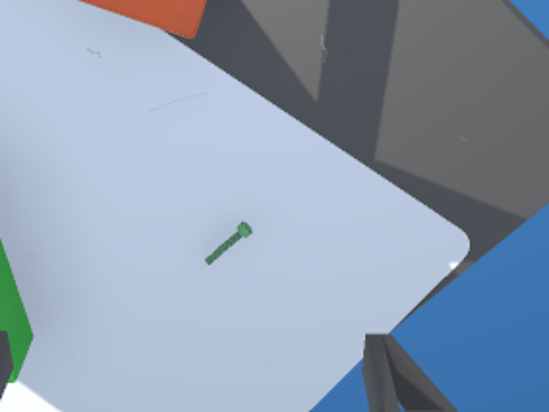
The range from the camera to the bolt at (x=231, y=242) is 28 cm.
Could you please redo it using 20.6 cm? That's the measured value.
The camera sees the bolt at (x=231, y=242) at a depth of 20.6 cm.
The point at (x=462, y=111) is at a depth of 19.3 cm.
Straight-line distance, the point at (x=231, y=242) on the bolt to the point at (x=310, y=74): 5.1 cm.
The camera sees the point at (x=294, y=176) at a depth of 20 cm.
